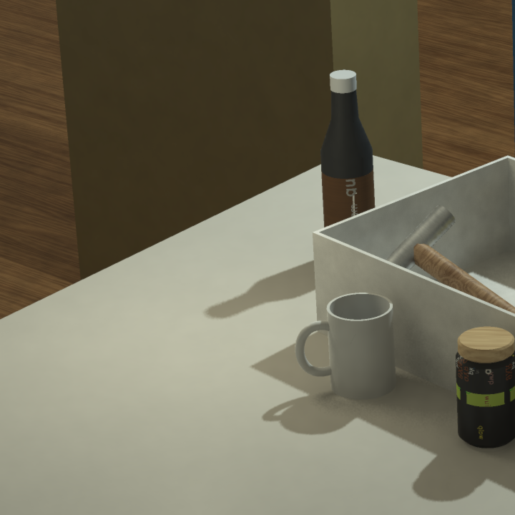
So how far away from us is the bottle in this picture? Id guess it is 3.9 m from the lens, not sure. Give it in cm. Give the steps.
Actual span ≈ 17.1 cm
Edges: (342, 70), (349, 216)
Span in the image = √((349 - 342)² + (216 - 70)²) = 146 px
Focal length ≈ 2890 px
Distance from the camera = focal length · actual span / span in the image = 2890 · 17.1 / 146 = 338.5 cm
